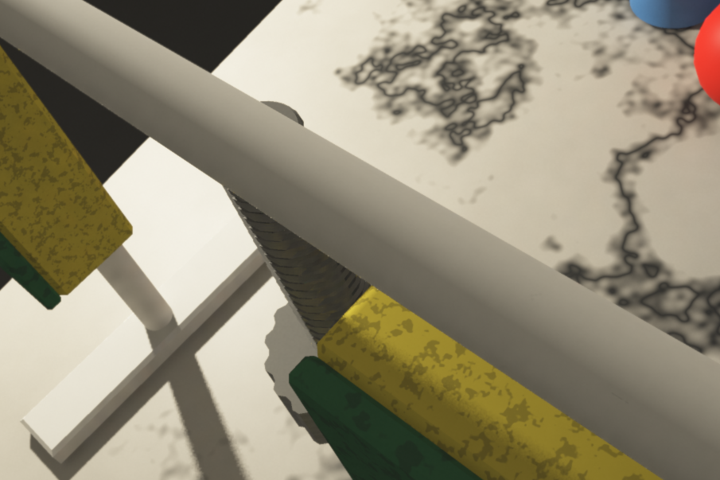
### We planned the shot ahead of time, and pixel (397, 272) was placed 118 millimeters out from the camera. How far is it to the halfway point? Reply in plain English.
It works out to 59 millimeters.

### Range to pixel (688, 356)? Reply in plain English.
101 millimeters.

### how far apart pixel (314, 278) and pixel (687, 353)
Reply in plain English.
Straight line: 93 millimeters.

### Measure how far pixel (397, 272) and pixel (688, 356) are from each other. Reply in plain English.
37 millimeters

